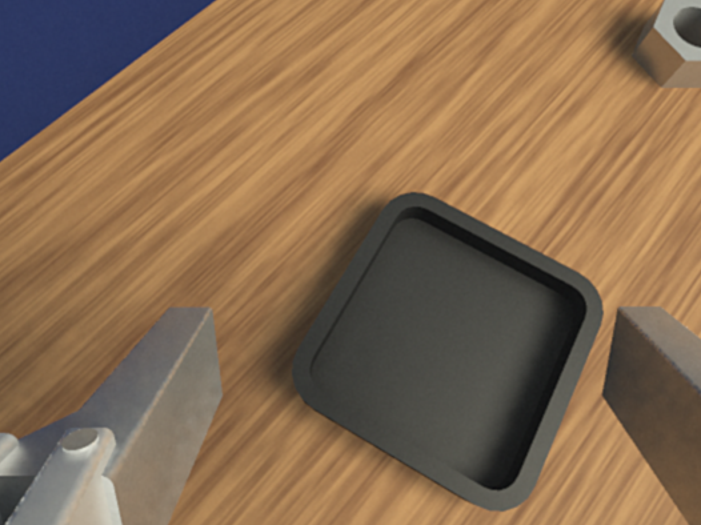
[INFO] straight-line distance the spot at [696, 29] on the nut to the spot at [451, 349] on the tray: 207 millimetres
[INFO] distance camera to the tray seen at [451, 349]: 213 millimetres
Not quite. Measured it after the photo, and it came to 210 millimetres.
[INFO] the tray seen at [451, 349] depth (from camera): 210 millimetres
